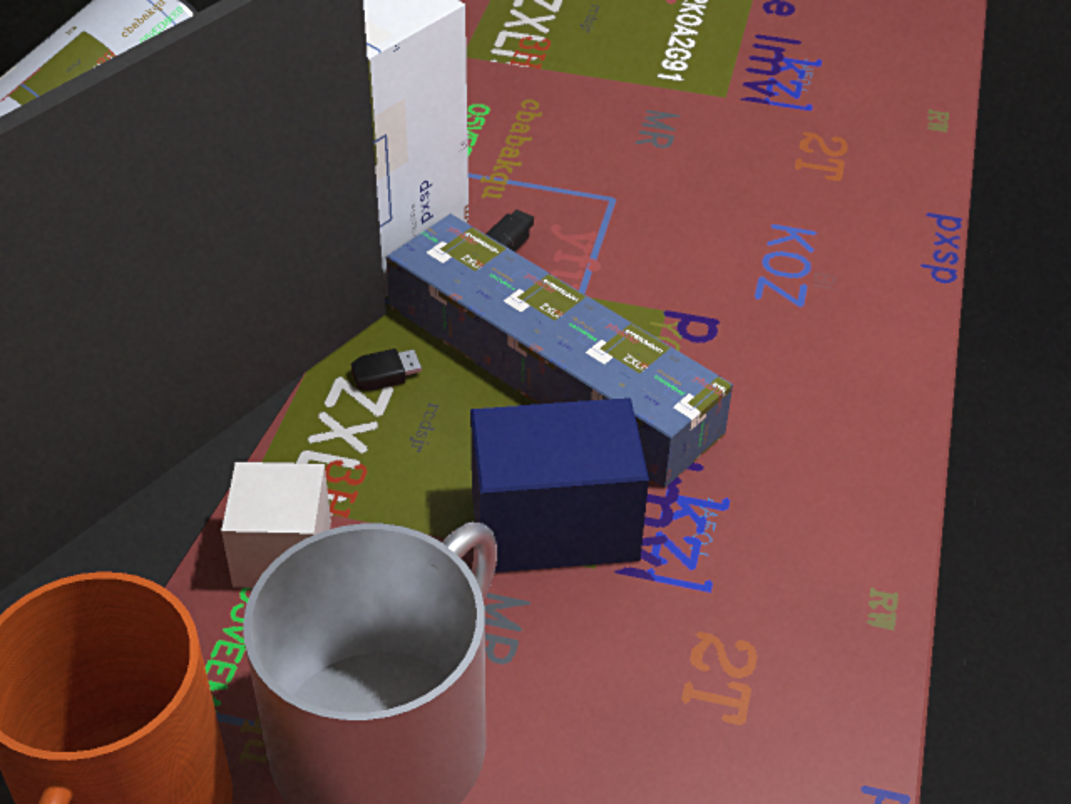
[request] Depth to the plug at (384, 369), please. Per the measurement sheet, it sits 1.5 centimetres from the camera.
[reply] I think there's been a mix-up: it looks like 79.7 centimetres, not 1.5 centimetres.
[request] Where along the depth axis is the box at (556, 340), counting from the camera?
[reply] 77.5 centimetres
